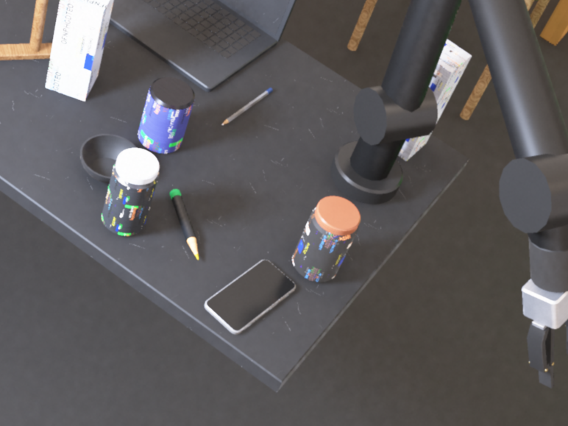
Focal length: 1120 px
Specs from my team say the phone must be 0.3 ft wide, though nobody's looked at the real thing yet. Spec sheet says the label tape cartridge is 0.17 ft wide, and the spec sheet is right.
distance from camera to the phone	5.5 ft
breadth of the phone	0.2 ft
